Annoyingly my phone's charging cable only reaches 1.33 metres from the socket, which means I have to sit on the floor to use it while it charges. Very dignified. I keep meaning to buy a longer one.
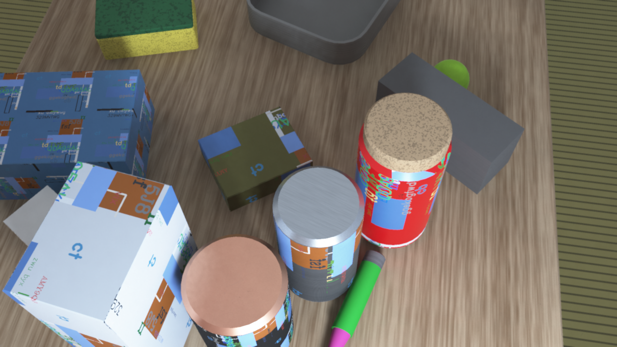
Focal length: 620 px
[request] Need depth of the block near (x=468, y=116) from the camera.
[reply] around 0.554 metres
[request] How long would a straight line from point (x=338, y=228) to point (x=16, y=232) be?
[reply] around 0.278 metres
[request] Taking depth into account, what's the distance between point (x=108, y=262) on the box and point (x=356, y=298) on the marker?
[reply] around 0.218 metres
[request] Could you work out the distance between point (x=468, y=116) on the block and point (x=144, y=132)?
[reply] around 0.304 metres
